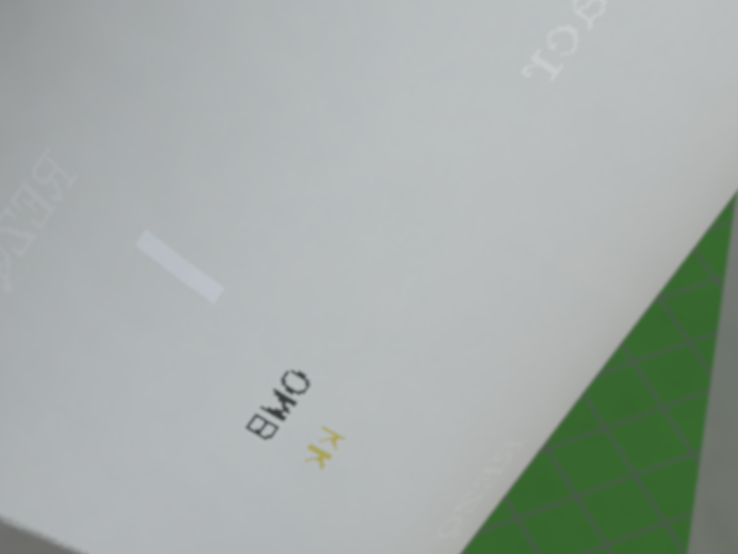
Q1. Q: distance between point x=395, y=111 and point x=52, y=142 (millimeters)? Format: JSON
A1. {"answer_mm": 27}

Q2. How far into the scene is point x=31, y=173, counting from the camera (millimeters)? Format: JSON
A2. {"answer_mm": 229}

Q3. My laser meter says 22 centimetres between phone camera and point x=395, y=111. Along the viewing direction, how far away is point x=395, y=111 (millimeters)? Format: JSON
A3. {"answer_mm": 220}

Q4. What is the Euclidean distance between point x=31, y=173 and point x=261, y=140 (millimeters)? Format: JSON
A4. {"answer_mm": 19}

